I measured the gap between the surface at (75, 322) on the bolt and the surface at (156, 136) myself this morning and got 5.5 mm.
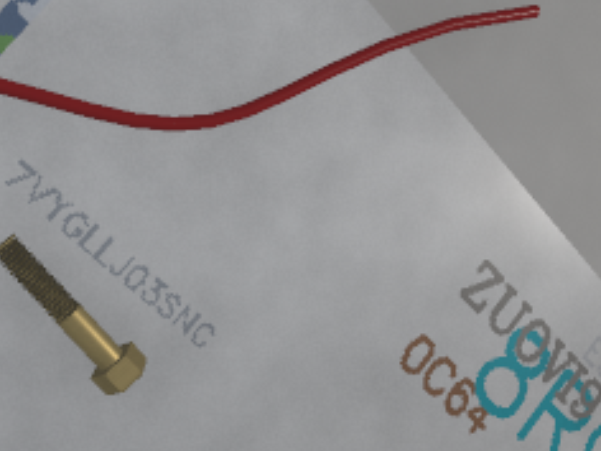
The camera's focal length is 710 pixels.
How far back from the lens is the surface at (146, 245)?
19.1cm
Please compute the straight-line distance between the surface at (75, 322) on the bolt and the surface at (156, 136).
5.5 mm can't be right. It looks like about 5.5cm.
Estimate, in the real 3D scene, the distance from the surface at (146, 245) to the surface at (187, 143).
3cm
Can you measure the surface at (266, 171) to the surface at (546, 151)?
10cm
